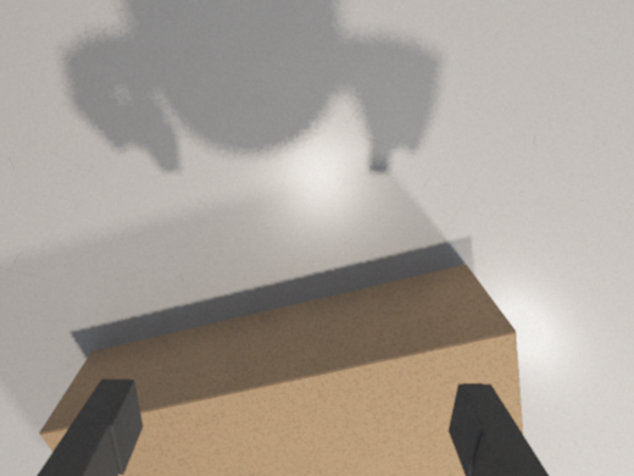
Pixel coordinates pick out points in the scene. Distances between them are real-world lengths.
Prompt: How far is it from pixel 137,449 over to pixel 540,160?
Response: Approximately 0.26 m

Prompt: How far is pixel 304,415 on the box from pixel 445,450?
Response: Approximately 0.079 m

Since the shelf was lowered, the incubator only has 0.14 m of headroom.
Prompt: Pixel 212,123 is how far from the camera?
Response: Approximately 0.225 m

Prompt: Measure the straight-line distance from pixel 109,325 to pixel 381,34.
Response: Approximately 0.226 m

